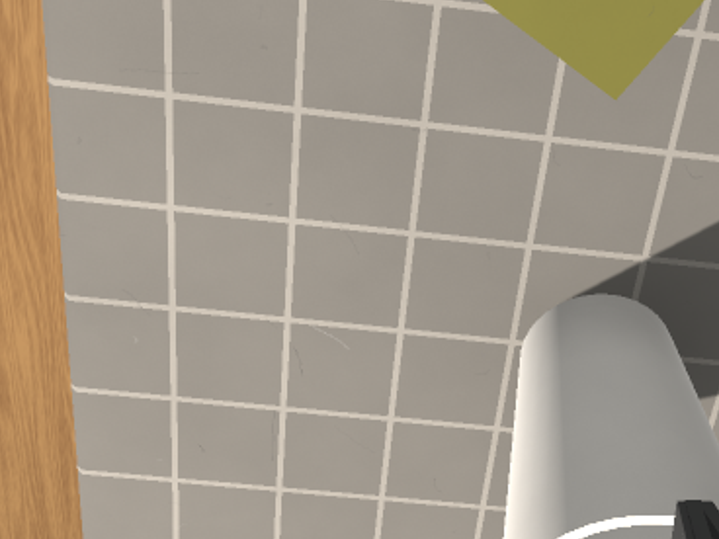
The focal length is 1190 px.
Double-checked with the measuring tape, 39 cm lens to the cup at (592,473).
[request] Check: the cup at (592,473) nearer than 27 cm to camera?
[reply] no
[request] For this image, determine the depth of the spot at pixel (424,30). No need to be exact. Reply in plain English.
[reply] 45 cm from the camera.
